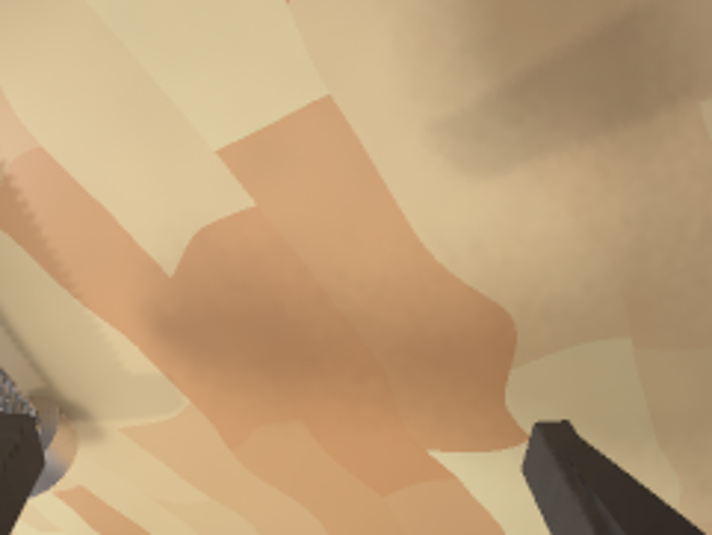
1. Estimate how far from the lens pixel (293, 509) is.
Maybe 17.8 centimeters.
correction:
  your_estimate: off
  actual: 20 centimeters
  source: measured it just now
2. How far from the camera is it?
From what you told me, 20 centimeters.
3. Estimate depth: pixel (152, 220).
It's 12.6 centimeters away.
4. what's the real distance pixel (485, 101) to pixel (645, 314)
I get 6.2 centimeters.
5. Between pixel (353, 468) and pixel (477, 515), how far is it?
4.8 centimeters
